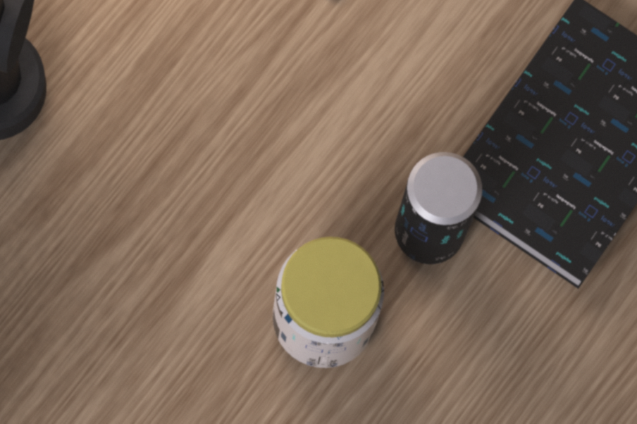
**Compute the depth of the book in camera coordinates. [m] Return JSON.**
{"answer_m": 2.05}

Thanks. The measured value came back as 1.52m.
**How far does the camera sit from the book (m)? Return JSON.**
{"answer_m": 1.52}

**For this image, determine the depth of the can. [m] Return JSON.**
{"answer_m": 1.42}

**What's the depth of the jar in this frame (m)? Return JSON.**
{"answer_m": 1.42}

